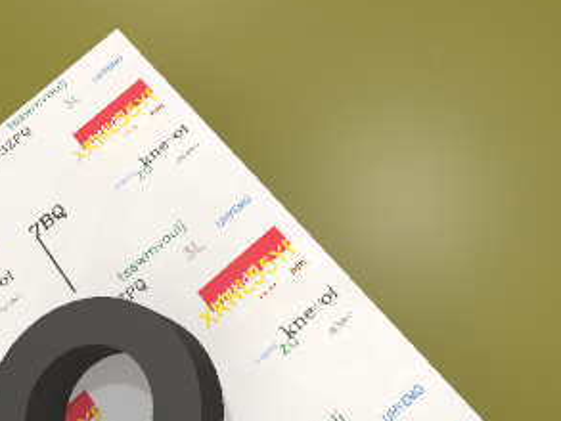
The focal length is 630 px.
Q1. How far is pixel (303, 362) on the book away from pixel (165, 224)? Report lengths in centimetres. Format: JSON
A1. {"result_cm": 5.5}

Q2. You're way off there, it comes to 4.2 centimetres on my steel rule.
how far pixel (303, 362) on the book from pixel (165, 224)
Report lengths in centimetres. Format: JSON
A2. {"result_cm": 4.2}

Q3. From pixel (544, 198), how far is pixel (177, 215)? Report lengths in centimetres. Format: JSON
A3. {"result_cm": 8.5}

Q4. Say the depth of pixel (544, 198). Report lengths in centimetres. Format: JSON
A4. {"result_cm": 14.8}

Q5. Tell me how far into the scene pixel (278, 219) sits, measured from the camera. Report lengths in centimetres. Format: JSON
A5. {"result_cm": 13.1}

